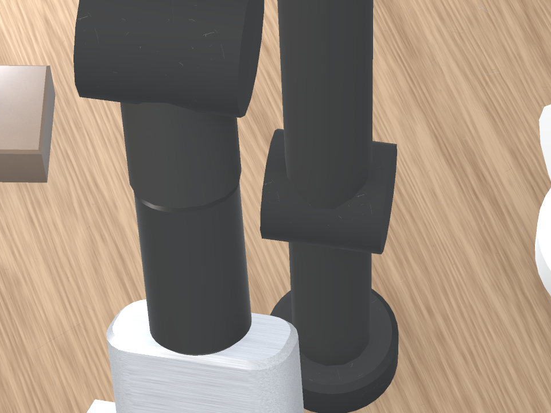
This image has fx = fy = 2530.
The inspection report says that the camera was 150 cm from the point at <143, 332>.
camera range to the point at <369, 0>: 165.8 cm
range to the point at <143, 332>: 150 cm
